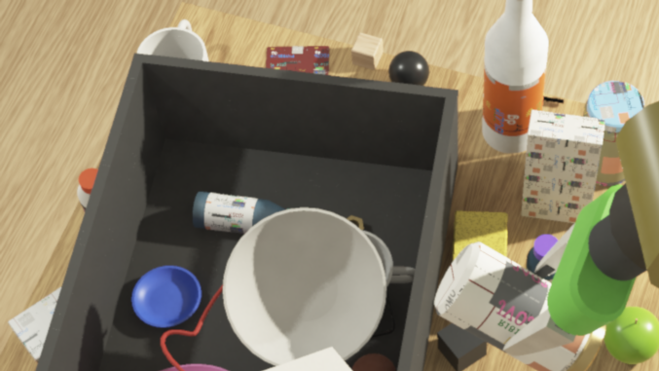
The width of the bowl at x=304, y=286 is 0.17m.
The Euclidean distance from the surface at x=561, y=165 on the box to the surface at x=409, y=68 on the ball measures 0.26m.
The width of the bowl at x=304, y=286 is 0.17m.
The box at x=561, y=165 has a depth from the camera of 1.62m.
